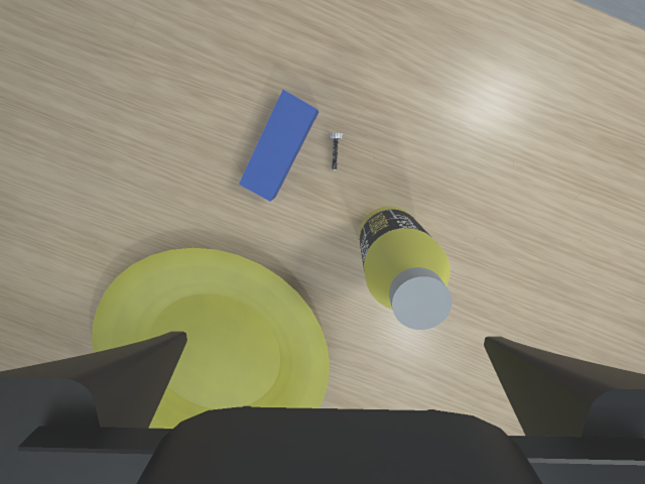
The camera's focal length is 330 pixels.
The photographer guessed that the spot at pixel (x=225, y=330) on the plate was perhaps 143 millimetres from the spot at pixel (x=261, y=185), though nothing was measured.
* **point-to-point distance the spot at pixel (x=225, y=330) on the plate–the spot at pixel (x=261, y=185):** 155 millimetres.
